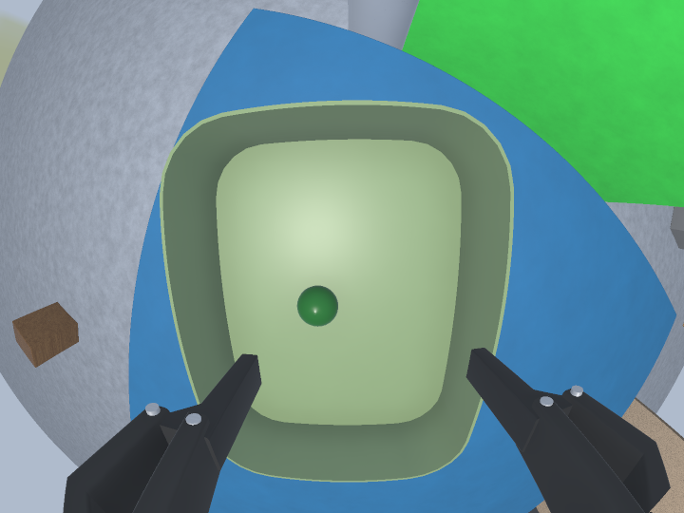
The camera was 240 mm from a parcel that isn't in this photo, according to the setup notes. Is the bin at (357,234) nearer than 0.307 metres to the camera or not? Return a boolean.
True
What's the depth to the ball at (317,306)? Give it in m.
0.196
